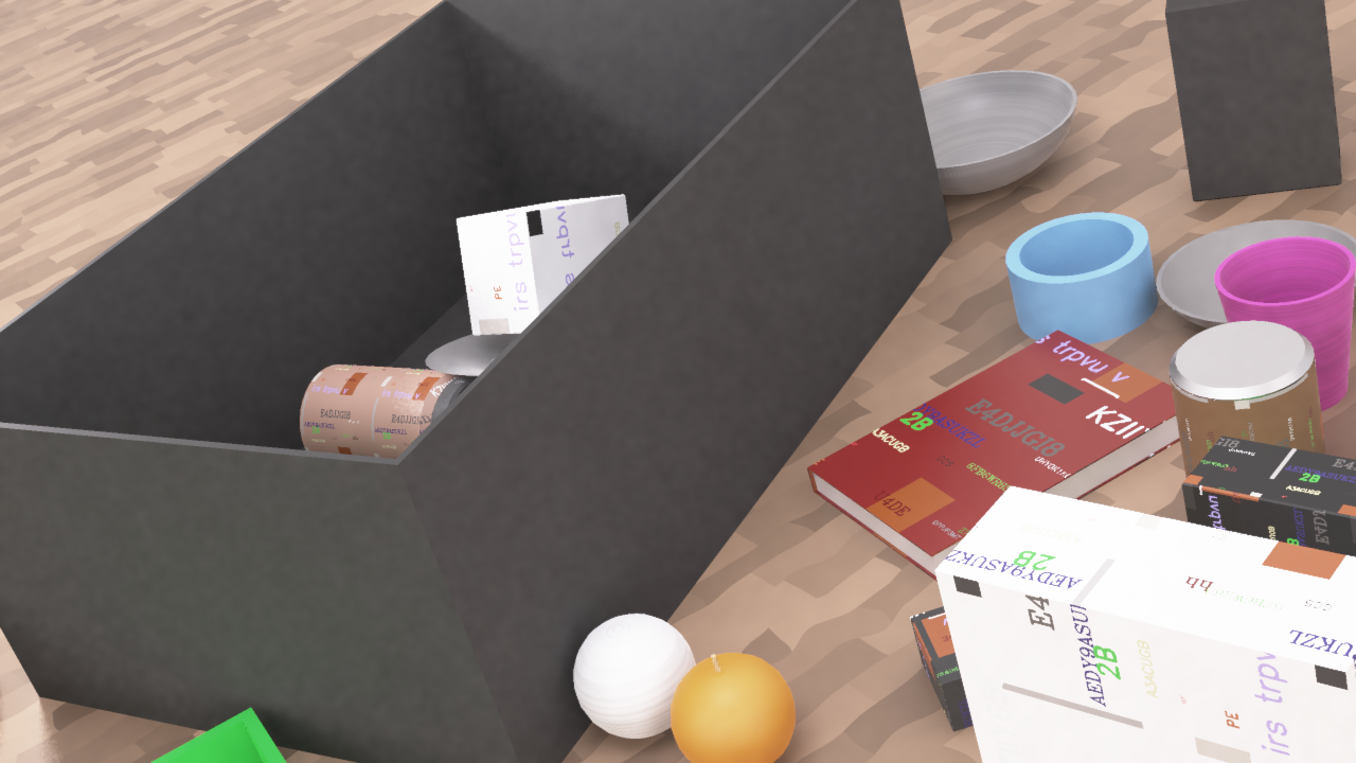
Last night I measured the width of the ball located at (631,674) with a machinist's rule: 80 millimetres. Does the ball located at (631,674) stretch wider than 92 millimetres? No
